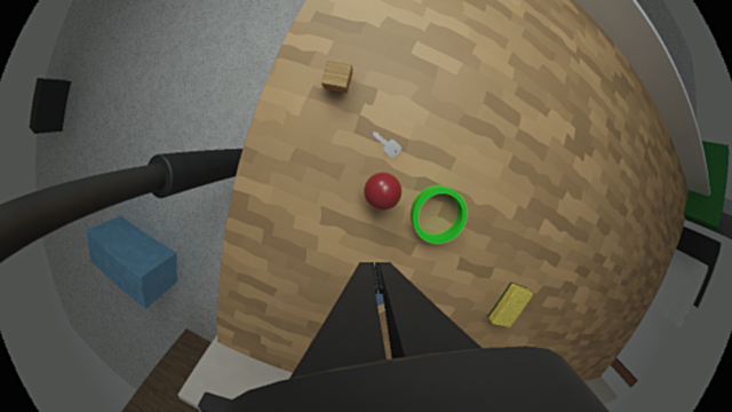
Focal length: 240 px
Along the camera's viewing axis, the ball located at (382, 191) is 0.327 m out.
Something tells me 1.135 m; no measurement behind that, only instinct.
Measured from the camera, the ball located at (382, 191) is 0.327 m away.
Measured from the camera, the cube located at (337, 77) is 0.306 m away.
